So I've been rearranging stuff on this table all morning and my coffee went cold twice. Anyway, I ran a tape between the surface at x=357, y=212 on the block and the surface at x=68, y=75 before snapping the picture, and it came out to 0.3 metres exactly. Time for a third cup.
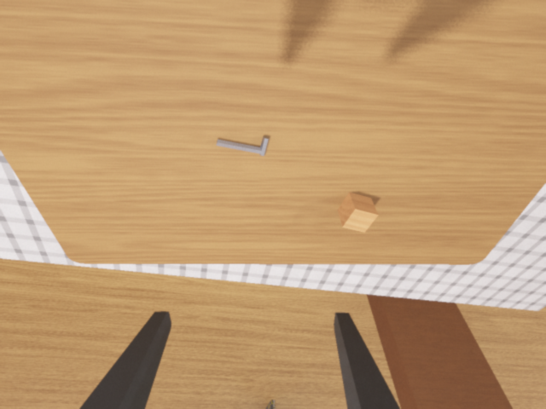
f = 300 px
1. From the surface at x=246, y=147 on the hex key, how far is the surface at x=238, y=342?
Approx. 2.189 metres.
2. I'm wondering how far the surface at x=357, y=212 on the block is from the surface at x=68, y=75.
0.3 metres.
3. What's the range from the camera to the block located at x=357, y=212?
Approx. 0.331 metres.
